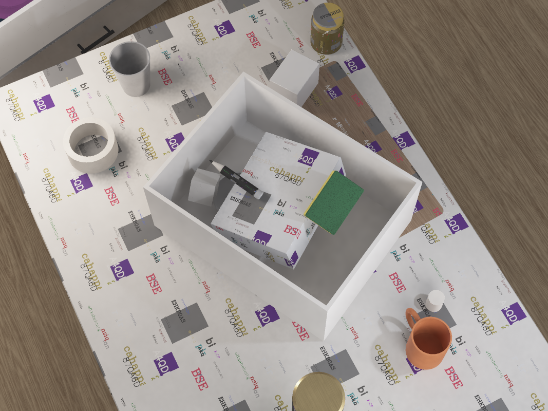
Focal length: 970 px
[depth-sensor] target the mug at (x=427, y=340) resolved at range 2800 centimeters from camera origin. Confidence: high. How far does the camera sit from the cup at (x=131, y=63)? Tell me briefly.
It's 200 centimeters away.
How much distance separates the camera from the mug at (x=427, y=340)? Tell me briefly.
2800 centimeters can't be right. It looks like about 177 centimeters.
